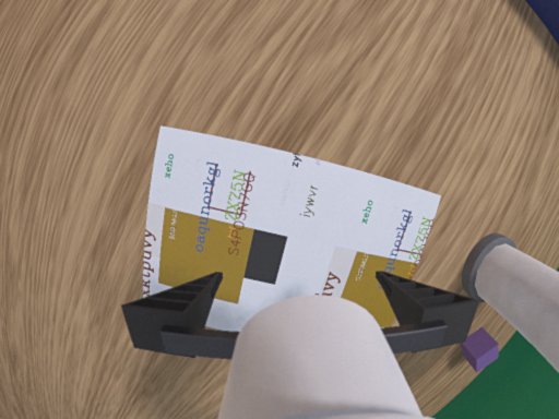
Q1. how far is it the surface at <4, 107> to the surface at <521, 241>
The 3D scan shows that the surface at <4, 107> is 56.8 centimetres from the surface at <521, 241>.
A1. 56.8 centimetres

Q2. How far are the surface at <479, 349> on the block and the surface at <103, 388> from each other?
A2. 45.1 centimetres

